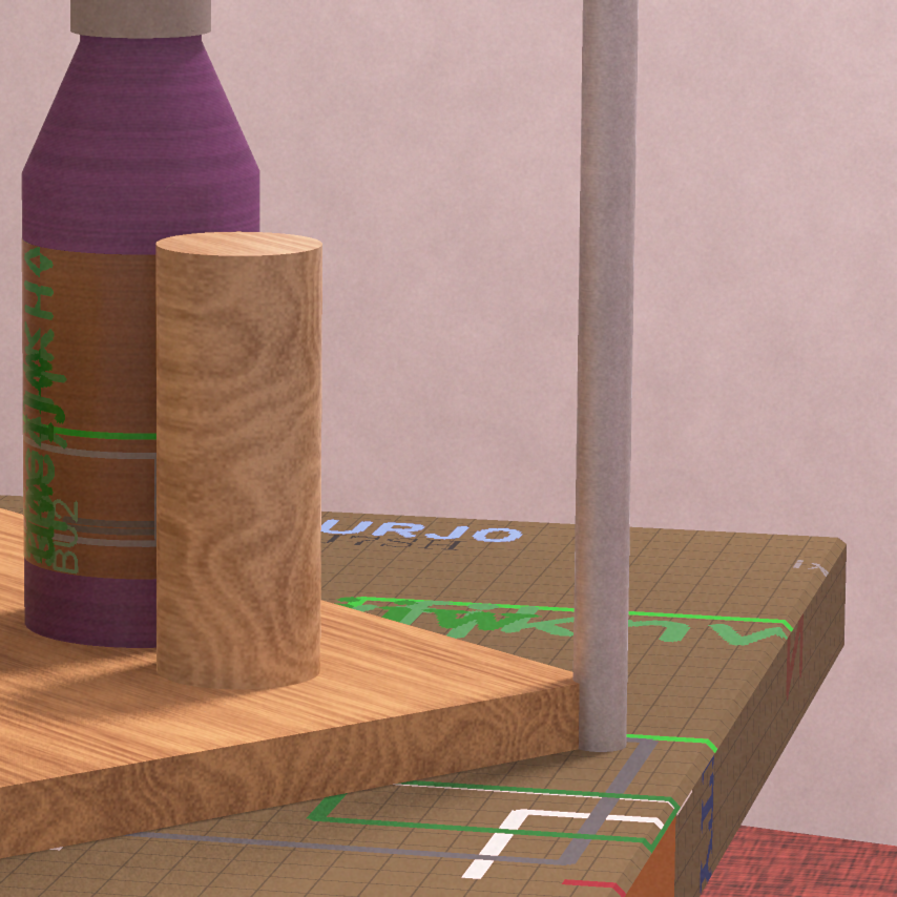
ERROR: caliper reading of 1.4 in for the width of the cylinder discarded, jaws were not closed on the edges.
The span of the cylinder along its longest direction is 3.7 in.
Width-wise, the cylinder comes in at 1.3 in.
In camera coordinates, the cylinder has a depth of 39.8 in.
